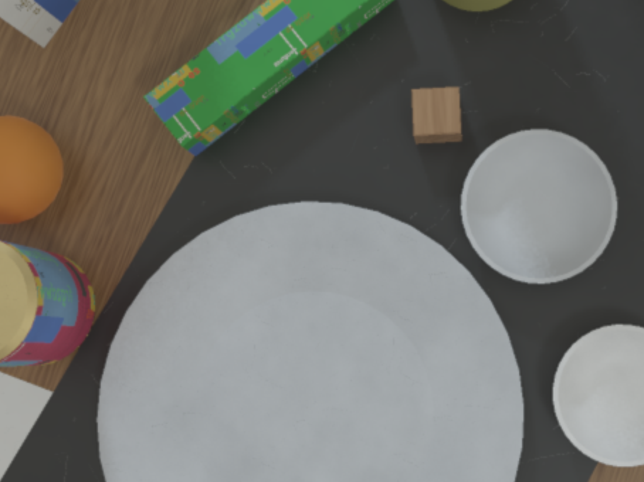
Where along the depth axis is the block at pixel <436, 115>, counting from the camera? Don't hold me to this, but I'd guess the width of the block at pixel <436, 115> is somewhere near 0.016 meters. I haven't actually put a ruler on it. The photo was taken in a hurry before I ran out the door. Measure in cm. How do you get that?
Actual span: about 3.0 cm
Opposite edges: (414, 116), (460, 114)
Span in the image = sqrt((460 - 414)^2 + (116 - 114)^2) = 46 px
Focal length: about 1160 px
Depth = focal length * actual span / span in the image = 1160 * 3.0 / 46 = 75.7 cm
